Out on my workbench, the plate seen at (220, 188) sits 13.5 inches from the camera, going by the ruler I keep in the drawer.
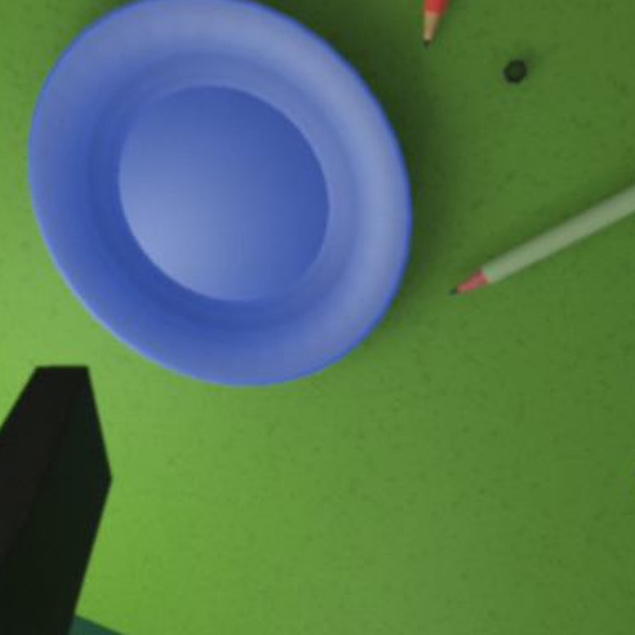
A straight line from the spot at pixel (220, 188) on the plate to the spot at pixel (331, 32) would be 3.5 inches long.
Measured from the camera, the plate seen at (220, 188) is 13.5 inches away.
